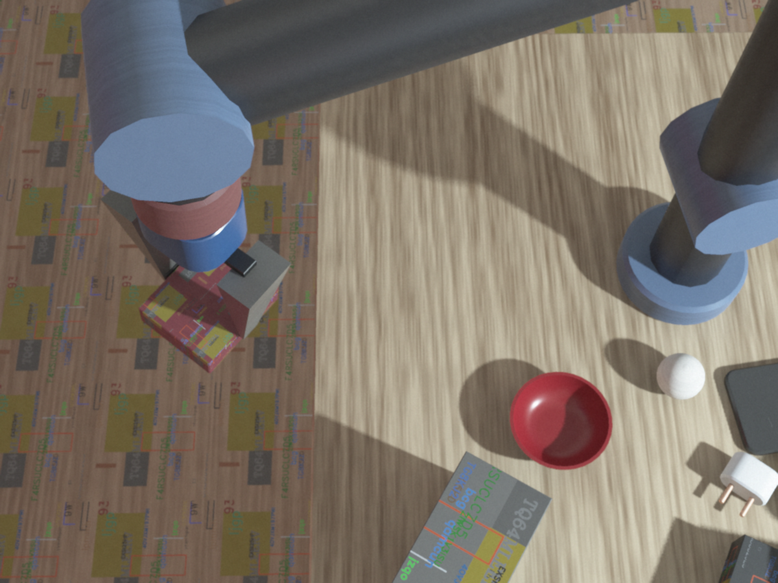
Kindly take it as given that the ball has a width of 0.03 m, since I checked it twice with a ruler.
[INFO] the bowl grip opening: 0.066 m
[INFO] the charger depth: 0.668 m
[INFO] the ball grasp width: 0.03 m
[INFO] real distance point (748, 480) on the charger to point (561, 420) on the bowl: 0.123 m
